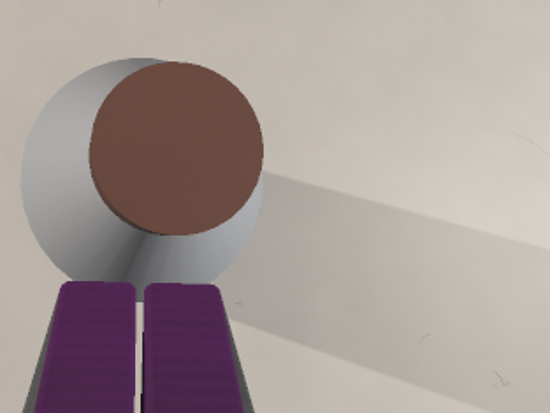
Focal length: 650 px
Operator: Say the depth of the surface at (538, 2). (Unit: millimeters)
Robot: 355 mm
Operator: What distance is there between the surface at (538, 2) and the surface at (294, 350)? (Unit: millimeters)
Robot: 216 mm
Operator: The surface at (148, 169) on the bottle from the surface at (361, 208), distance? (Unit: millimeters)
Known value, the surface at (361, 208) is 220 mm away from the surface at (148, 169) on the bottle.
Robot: 220 mm
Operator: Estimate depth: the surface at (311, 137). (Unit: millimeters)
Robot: 314 mm
